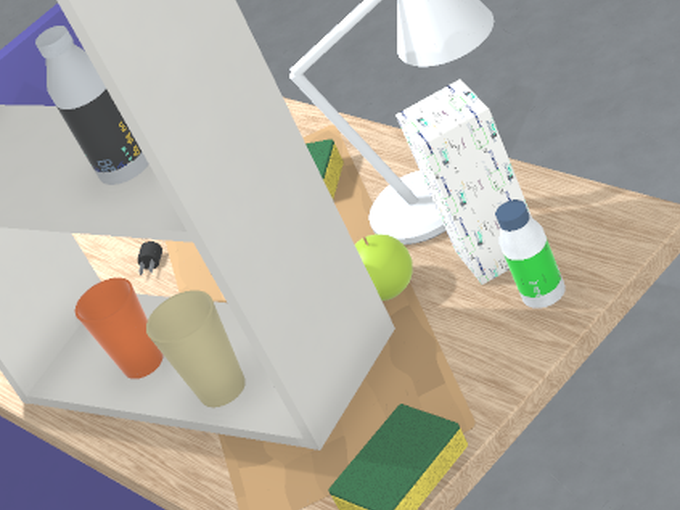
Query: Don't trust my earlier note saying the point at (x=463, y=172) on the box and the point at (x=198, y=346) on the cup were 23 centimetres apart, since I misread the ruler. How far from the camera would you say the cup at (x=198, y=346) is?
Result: About 164 centimetres.
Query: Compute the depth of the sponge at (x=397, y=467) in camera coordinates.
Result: About 152 centimetres.
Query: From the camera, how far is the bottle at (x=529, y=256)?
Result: About 161 centimetres.
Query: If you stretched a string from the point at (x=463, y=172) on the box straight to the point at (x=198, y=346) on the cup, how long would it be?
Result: About 30 centimetres.
